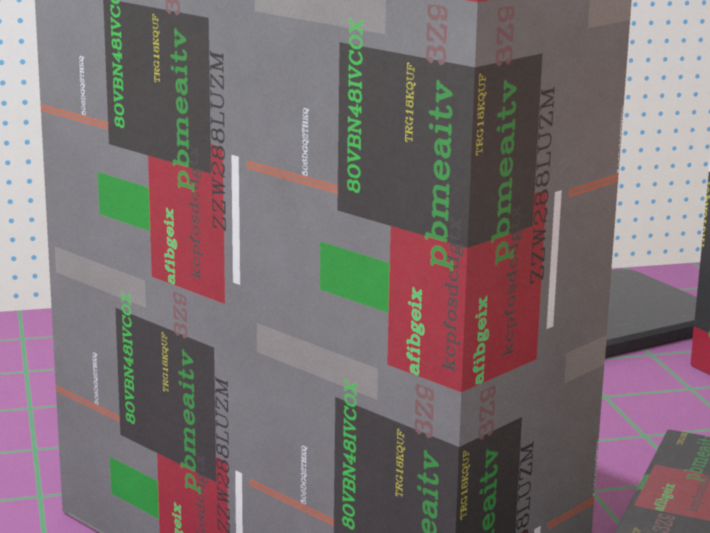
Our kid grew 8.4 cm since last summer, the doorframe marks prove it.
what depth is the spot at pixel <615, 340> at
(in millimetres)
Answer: 635 mm
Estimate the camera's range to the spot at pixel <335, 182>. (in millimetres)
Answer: 370 mm
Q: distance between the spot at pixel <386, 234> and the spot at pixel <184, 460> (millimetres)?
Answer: 119 mm
